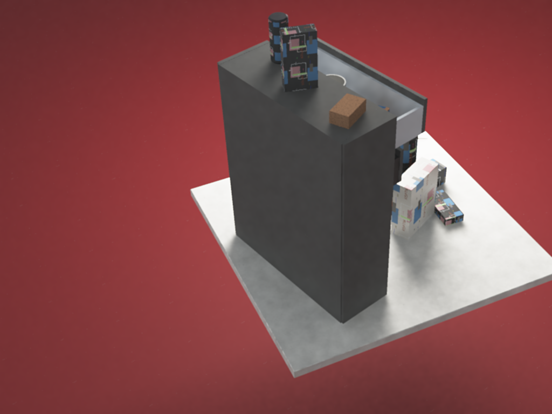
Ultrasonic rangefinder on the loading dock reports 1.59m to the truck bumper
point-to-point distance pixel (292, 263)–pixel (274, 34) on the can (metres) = 0.69
